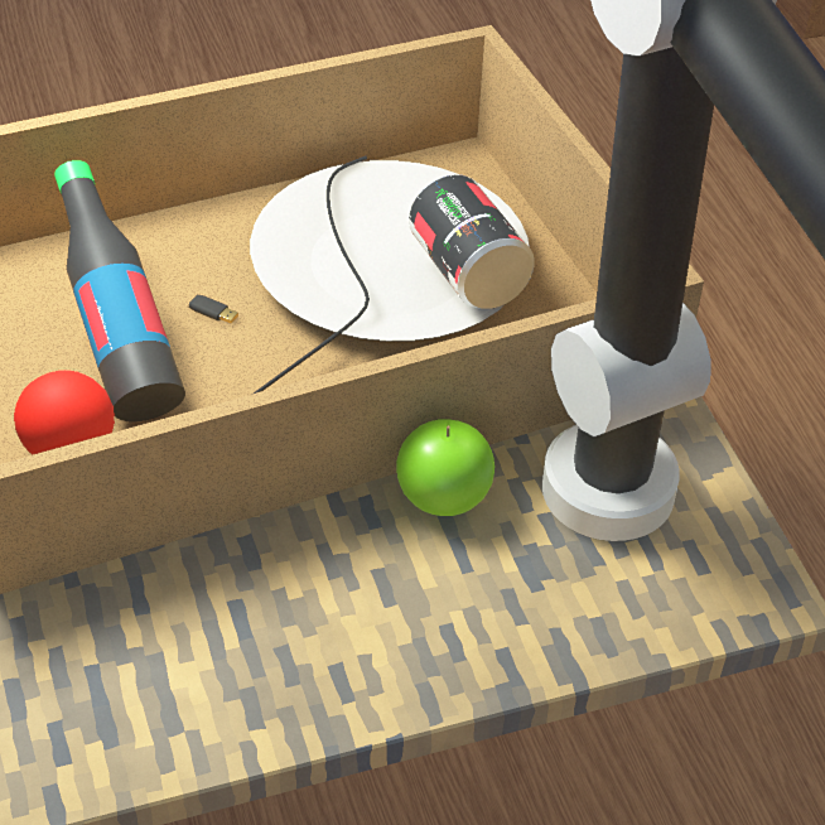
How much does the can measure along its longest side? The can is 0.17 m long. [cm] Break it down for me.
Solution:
Real span ≈ 17.0 cm (your figure)
So the length is 17.0 cm.
